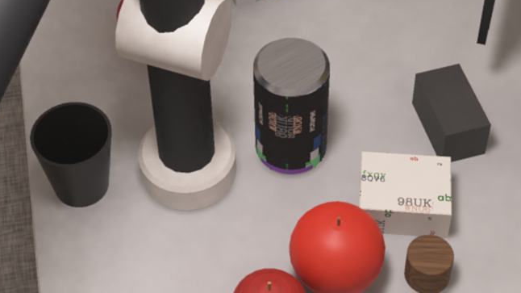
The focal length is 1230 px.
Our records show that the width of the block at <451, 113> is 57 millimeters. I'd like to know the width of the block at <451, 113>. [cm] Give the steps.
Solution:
Real size = 5.7 cm (from the question)
No estimate is needed, so the answer is 5.7 cm.
